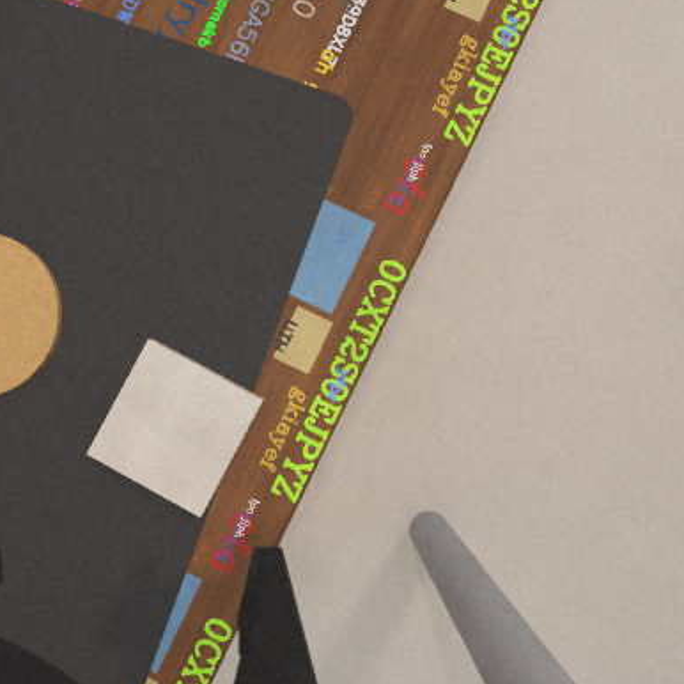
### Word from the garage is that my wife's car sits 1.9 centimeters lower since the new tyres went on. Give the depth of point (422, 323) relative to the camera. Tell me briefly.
Roughly 111.1 centimeters from the viewpoint.

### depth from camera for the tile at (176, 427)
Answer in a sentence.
Its depth is about 24 centimeters.

